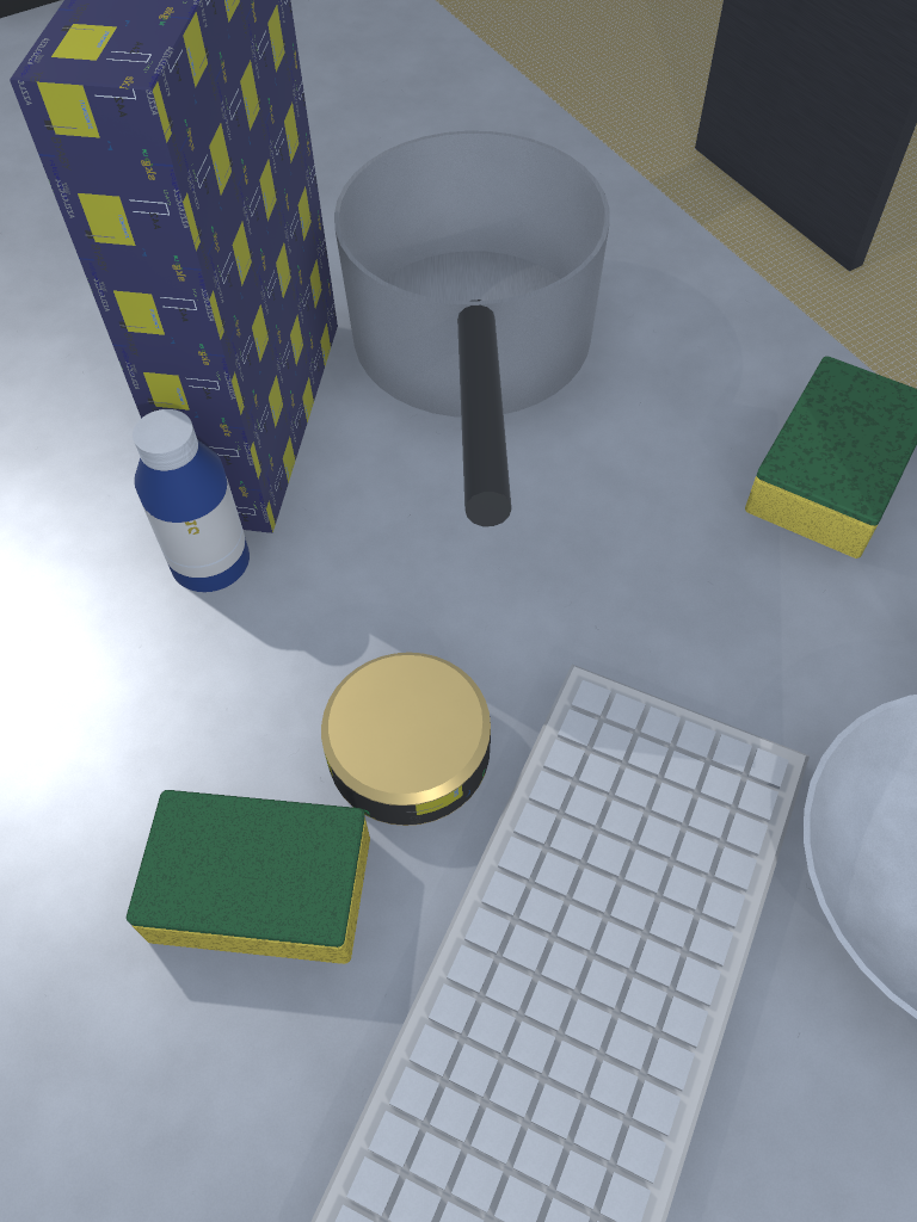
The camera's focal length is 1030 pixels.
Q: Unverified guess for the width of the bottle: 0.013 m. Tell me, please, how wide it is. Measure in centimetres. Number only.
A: 4.6
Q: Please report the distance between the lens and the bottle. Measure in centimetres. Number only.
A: 53.6
